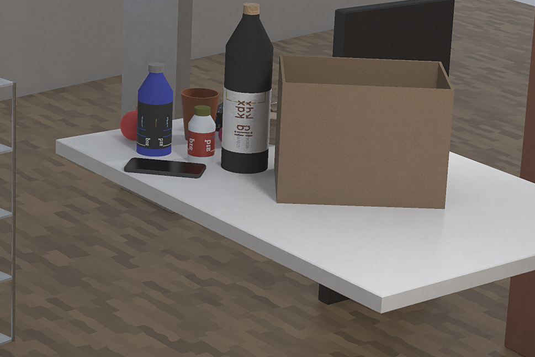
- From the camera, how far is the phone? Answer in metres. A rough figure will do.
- The z-distance from the camera to the phone is 3.2 meters.
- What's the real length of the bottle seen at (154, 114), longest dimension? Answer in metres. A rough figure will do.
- The true length of the bottle seen at (154, 114), not its pixel size, is 0.2 meters.
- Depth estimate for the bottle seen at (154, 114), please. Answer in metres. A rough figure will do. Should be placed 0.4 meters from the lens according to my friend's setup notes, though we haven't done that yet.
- The camera sees the bottle seen at (154, 114) at a depth of 3.2 meters.
